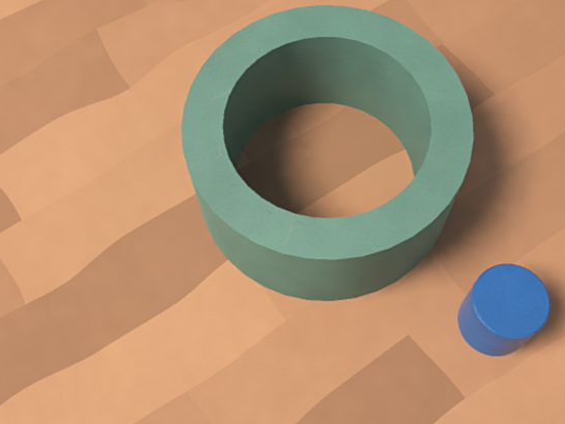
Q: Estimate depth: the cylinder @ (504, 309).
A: About 26.2 centimetres.
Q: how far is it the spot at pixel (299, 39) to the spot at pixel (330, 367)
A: About 12.6 centimetres.
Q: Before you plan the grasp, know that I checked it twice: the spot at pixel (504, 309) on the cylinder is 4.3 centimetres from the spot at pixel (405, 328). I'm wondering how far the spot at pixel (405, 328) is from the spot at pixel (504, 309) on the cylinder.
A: 4.3 centimetres.
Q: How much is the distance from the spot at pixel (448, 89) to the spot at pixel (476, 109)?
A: About 5.7 centimetres.
